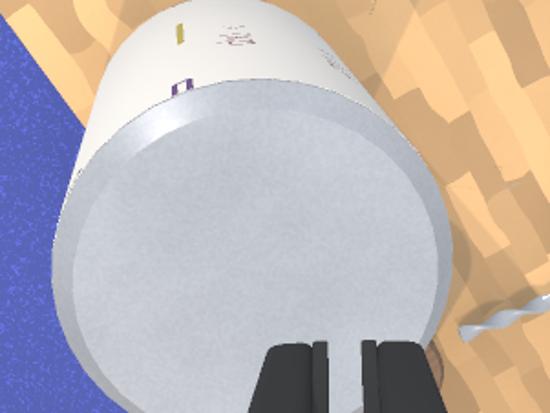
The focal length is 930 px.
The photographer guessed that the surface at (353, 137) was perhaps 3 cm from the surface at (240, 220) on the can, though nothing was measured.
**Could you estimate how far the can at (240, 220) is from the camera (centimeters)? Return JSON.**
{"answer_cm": 16.3}

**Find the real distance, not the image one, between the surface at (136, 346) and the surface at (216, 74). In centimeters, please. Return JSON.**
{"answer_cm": 5.1}

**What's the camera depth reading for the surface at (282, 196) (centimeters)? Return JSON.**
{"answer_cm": 16.2}

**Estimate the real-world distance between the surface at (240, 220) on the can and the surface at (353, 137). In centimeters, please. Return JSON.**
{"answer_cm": 2.4}

